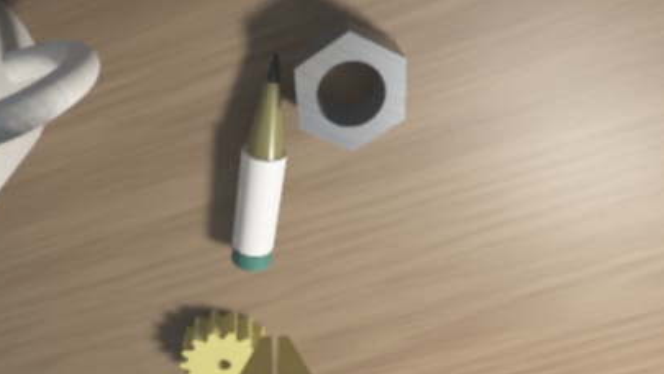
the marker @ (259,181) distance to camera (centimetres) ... 22.6
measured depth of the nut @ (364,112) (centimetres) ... 22.2
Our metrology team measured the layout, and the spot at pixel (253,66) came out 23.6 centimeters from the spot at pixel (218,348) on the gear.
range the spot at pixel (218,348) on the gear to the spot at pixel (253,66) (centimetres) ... 23.6
